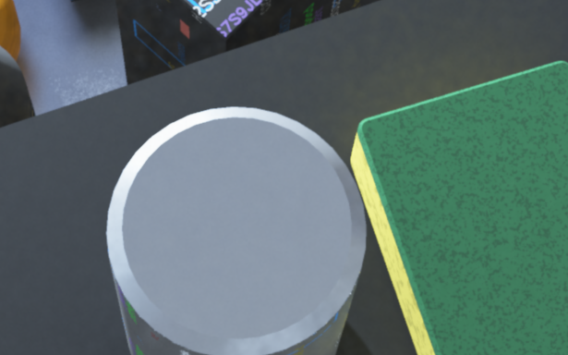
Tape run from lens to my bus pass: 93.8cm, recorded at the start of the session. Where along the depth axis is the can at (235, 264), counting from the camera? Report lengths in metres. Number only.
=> 0.466
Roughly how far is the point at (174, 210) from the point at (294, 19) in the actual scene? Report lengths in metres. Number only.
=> 0.262
